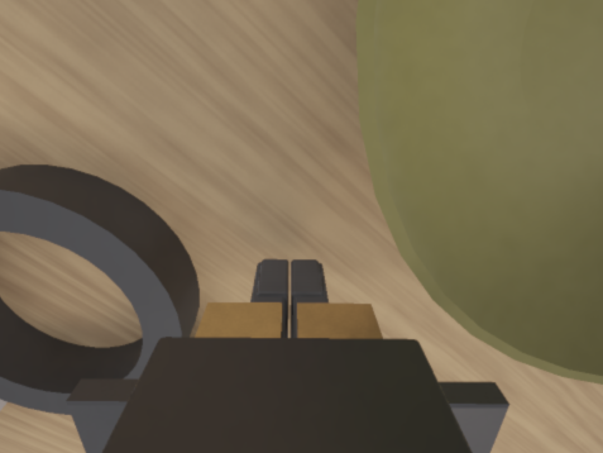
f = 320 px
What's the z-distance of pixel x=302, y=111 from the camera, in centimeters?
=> about 10.5 cm
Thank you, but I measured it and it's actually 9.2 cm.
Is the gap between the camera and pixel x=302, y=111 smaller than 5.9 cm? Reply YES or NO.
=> NO
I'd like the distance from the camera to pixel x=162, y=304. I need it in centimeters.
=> about 9.7 cm
